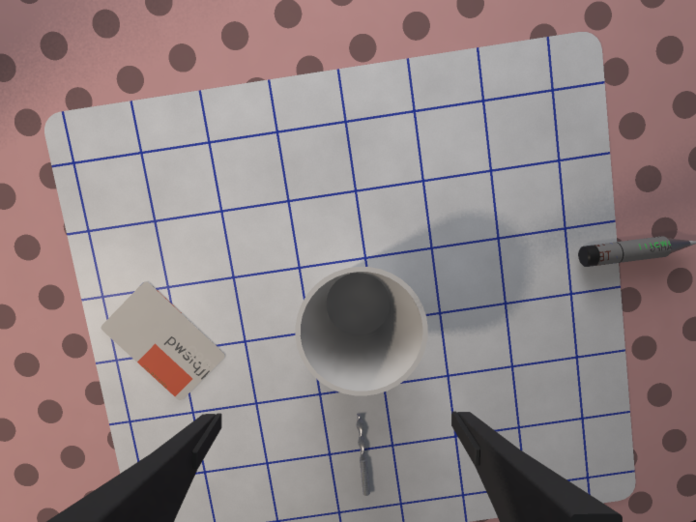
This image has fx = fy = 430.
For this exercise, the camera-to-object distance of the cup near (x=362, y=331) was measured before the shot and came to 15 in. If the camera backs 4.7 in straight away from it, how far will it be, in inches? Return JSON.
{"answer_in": 19.7}
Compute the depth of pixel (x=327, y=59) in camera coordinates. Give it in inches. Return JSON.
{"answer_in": 14.2}
